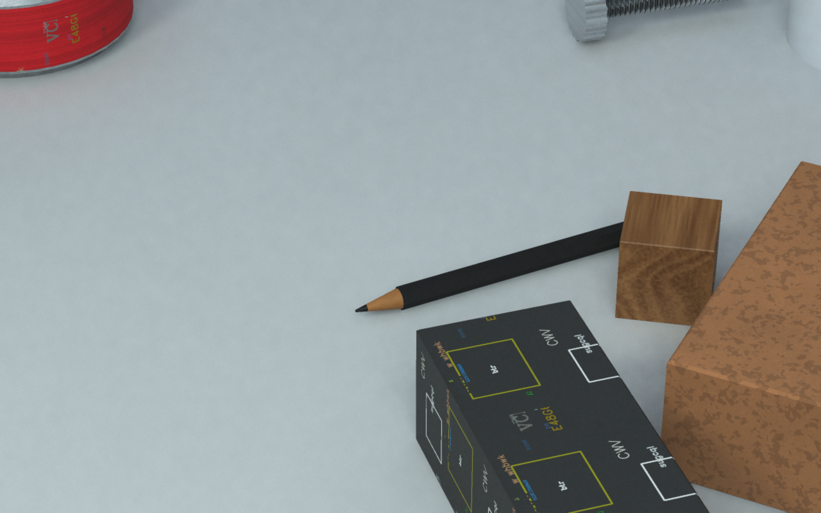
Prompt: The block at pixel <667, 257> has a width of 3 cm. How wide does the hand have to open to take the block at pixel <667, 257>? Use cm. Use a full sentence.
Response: The block at pixel <667, 257> measures 3 cm across.

